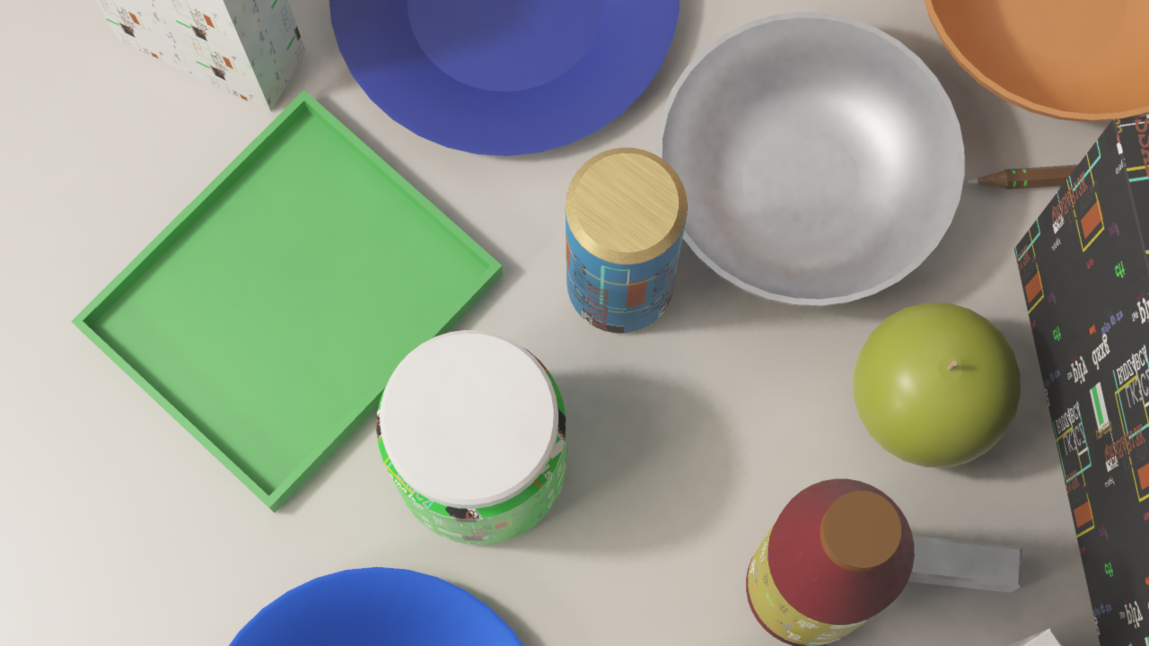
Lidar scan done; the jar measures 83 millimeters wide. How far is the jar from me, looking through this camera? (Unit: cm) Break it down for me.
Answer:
True size ≈ 8.3 cm (as stated)
Endpoints: (377, 437), (565, 437)
Size in pixels = 565 - 377 = 188 px
Focal length ≈ 2000 px
Distance = focal length * true size / size in pixels = 2000 * 8.3 / 188 = 88.3 cm
